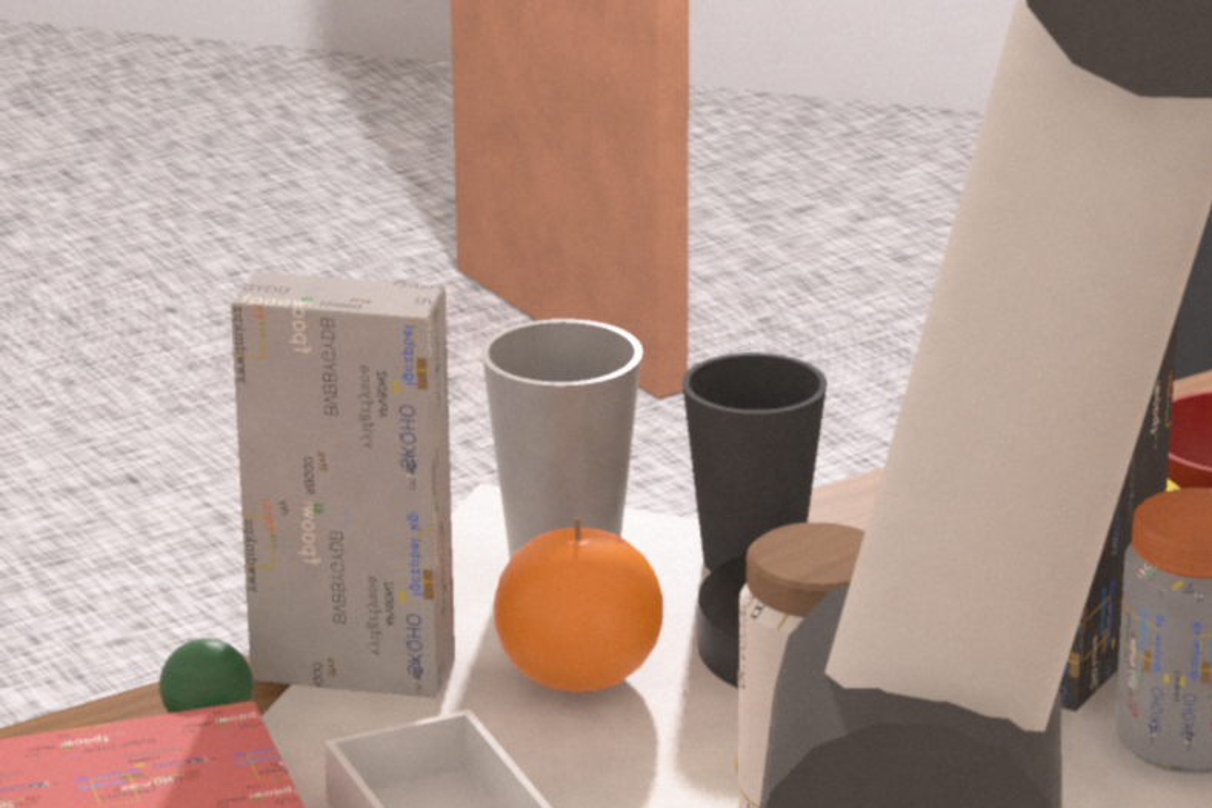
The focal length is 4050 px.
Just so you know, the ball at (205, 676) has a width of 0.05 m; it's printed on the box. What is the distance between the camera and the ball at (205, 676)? 2.29 m
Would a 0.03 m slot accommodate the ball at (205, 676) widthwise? nope
